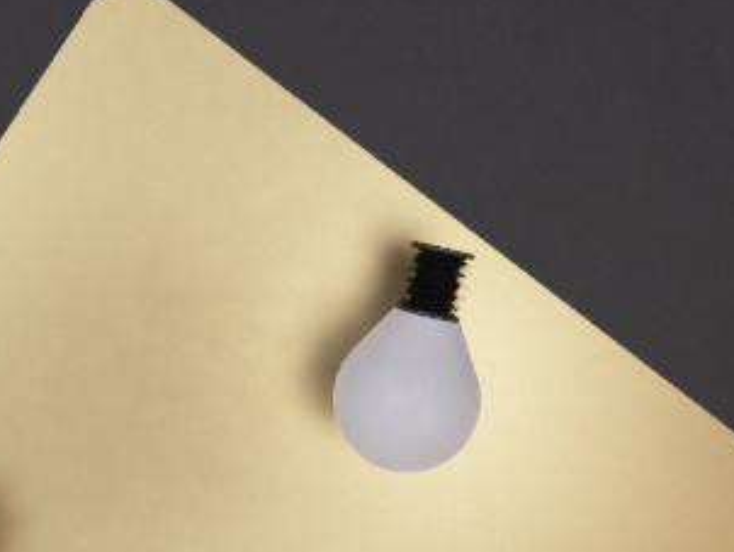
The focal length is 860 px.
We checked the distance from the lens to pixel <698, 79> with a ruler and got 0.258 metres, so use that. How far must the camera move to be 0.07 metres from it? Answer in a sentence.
That comes to 0.188 metres.
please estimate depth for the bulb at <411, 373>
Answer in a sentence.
The bulb at <411, 373> is at a depth of 0.209 metres.
